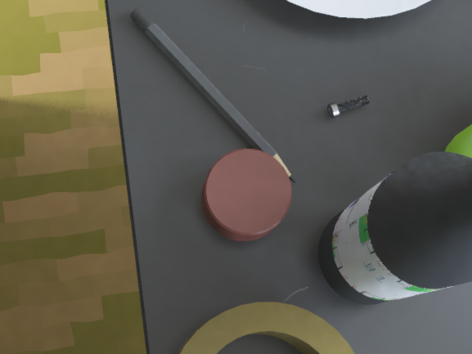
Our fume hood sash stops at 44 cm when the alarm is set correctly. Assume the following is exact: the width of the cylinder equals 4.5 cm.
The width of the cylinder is 4.5 cm.
